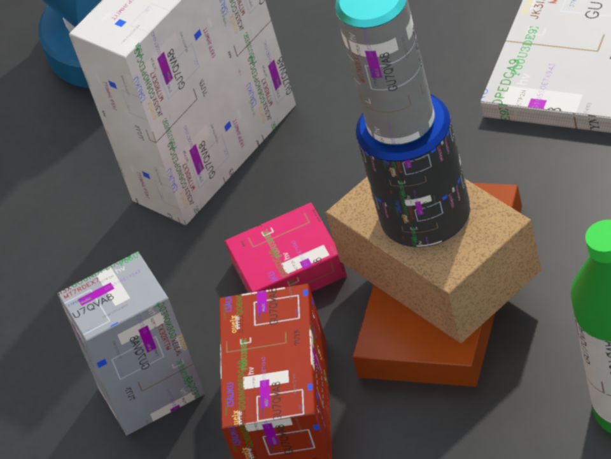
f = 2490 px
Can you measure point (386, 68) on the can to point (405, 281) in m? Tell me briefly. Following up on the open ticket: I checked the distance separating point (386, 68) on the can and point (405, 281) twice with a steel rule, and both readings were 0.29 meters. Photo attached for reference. Straight-line distance, point (386, 68) on the can to point (405, 281): 0.29 metres.
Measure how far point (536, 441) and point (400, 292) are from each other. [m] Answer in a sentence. Going straight from point (536, 441) to point (400, 292) covers 0.22 metres.
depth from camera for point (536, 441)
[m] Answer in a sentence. The z-distance from the camera to point (536, 441) is 2.52 metres.
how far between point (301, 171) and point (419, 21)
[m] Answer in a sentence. Between point (301, 171) and point (419, 21), the distance is 0.26 metres.
